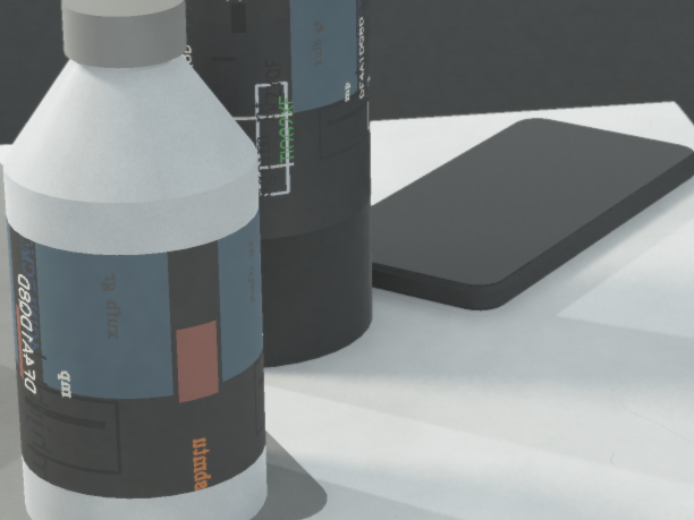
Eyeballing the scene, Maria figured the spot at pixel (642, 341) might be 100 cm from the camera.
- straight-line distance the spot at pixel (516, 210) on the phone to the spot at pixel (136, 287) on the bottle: 24.6 cm
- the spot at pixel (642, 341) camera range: 82.4 cm
